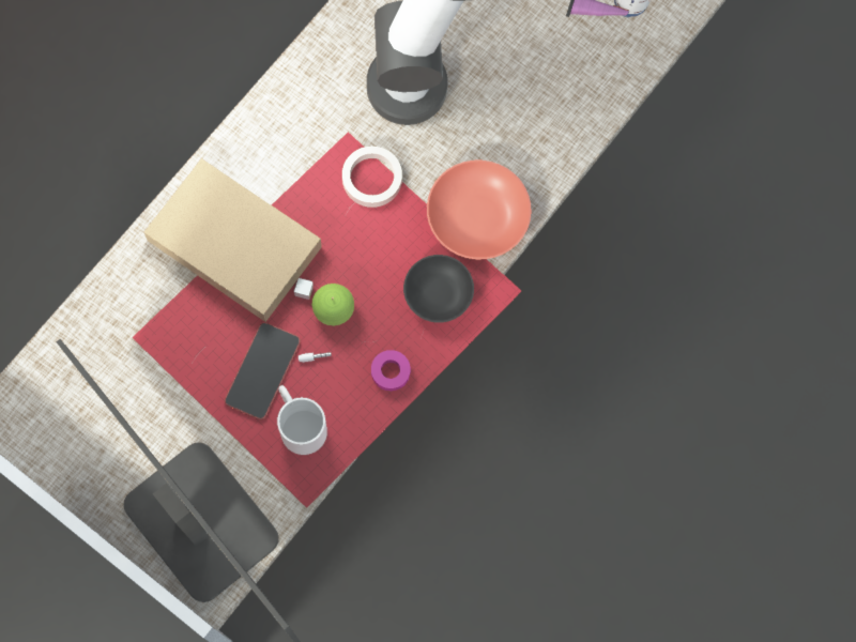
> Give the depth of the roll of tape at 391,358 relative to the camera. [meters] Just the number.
2.68
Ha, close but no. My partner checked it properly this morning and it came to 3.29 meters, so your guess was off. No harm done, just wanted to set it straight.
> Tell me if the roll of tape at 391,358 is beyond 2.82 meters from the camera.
Yep
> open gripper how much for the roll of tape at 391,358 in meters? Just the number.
0.08
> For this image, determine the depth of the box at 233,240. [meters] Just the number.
3.31
